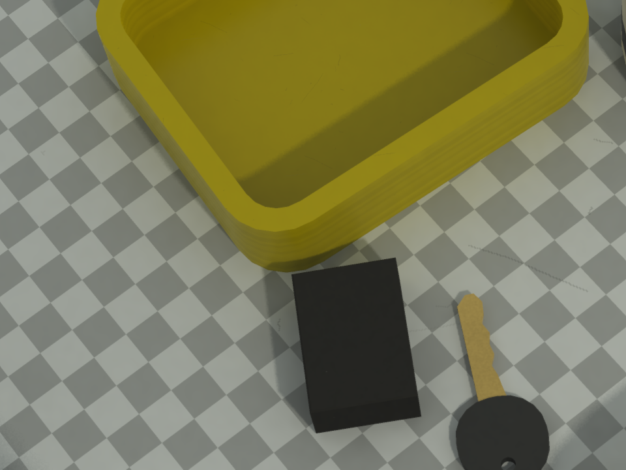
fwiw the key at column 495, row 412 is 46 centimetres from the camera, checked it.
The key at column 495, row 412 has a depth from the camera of 46 centimetres.
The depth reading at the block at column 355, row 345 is 46 centimetres.
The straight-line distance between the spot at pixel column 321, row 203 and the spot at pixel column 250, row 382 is 4 centimetres.
